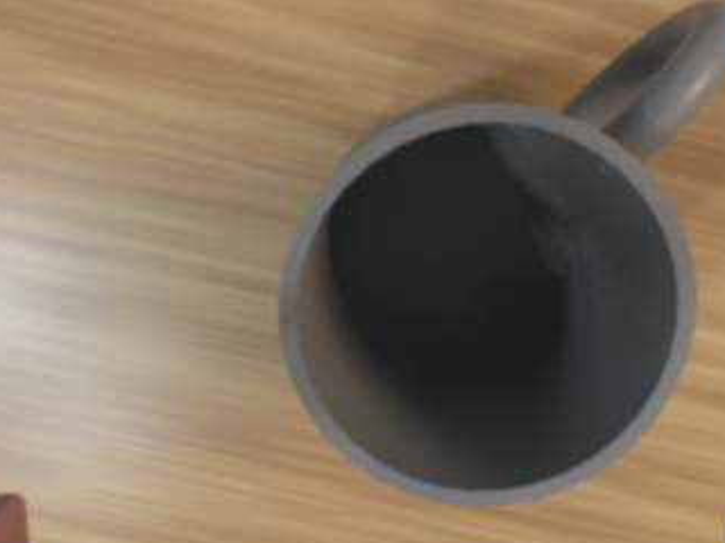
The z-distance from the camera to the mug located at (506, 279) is 22.8 cm.
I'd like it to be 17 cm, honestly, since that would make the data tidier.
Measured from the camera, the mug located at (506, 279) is 22.8 cm away.
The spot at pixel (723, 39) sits 15.1 cm from the camera.
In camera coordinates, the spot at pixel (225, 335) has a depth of 23.7 cm.
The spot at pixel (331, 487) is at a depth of 24.5 cm.
